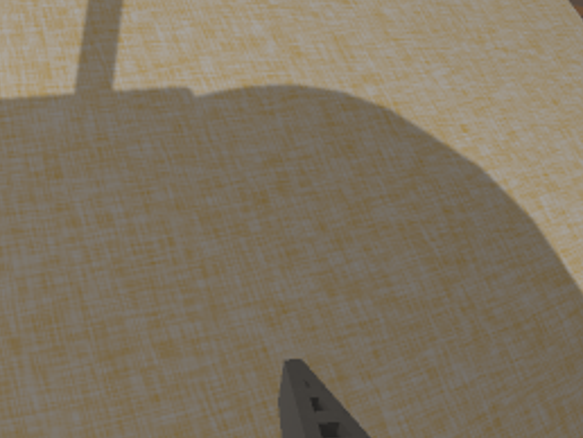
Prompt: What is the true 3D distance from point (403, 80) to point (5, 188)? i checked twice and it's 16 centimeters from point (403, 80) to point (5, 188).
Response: 16 centimeters

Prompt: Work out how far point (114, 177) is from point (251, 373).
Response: 7.3 centimeters

